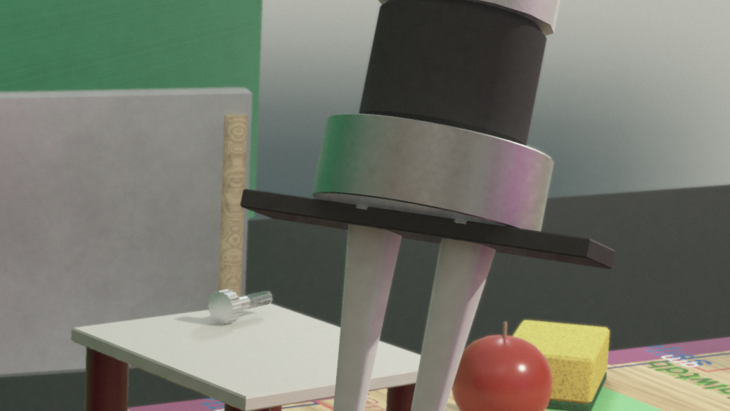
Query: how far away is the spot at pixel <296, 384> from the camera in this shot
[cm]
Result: 125cm
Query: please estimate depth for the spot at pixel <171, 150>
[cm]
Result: 278.9cm
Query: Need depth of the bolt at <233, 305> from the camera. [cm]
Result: 136.4cm
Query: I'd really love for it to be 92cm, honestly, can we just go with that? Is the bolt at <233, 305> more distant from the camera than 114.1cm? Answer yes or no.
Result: Yes
